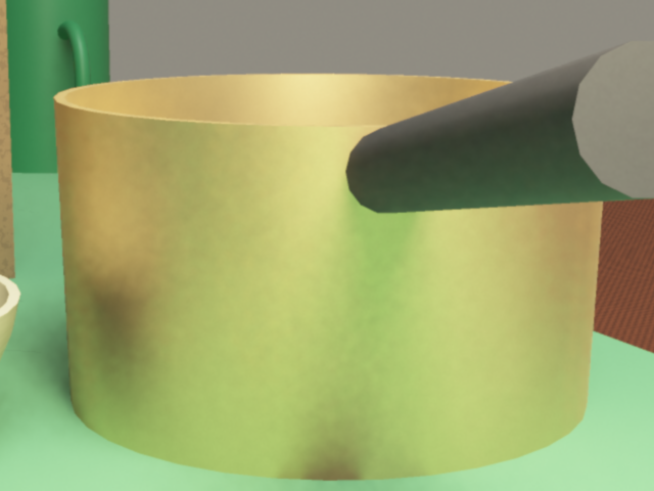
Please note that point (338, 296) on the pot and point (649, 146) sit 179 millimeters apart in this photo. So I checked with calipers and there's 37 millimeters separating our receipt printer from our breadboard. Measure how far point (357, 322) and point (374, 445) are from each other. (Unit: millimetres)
34
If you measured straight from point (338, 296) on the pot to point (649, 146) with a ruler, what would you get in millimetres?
179
